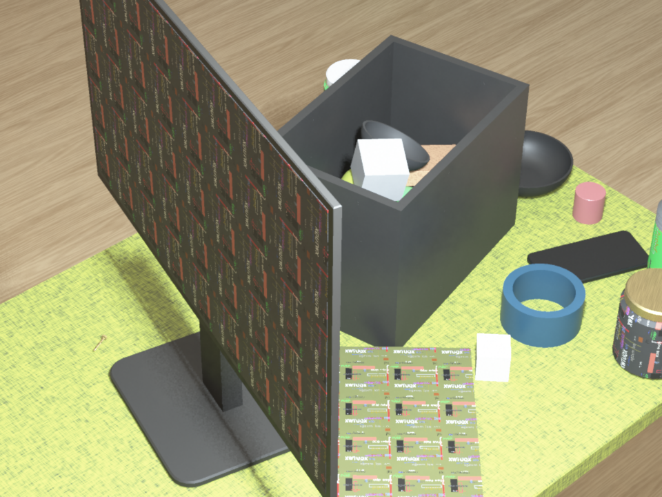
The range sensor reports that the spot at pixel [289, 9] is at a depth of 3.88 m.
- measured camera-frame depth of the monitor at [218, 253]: 1.65 m
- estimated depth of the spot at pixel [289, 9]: 3.88 m
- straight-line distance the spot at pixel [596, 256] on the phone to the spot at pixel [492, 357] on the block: 0.27 m
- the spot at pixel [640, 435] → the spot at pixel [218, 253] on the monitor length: 1.37 m
